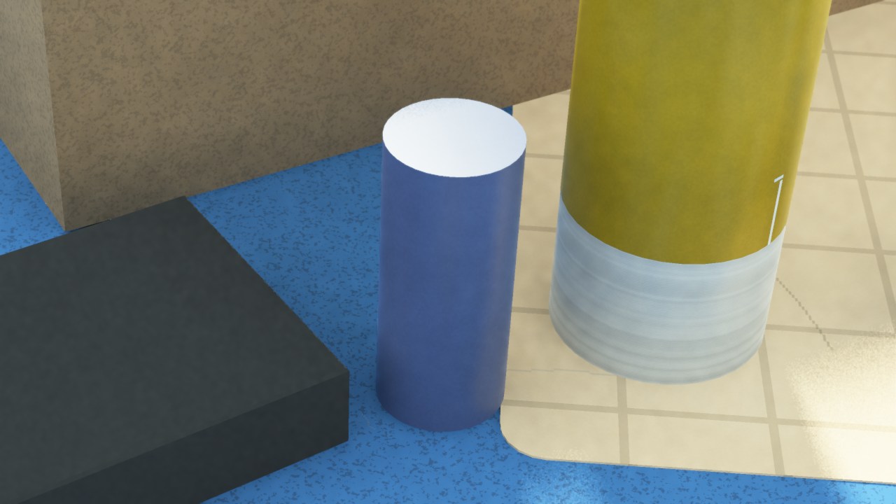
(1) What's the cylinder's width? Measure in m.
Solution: 0.03
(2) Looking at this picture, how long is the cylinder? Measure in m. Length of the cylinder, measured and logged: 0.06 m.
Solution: 0.06
